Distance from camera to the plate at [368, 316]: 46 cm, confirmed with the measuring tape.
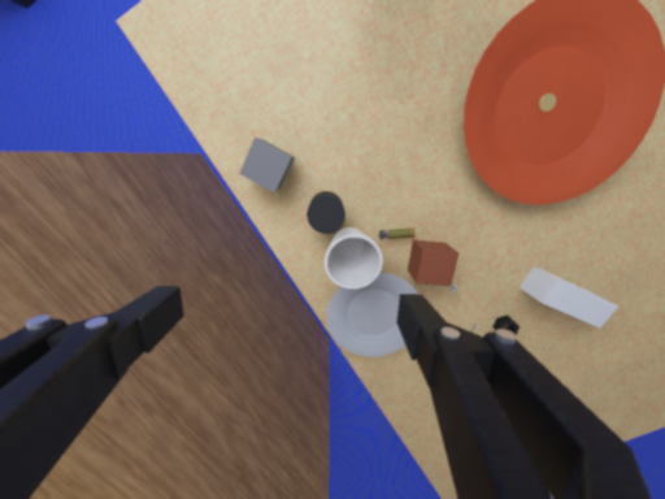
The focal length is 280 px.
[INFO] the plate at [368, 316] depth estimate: 46 cm.
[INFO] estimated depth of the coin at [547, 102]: 36 cm.
